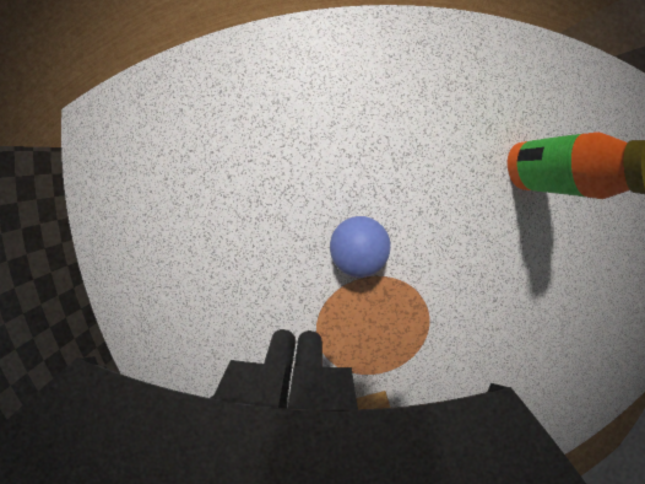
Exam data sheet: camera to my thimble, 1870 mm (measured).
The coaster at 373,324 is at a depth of 220 mm.
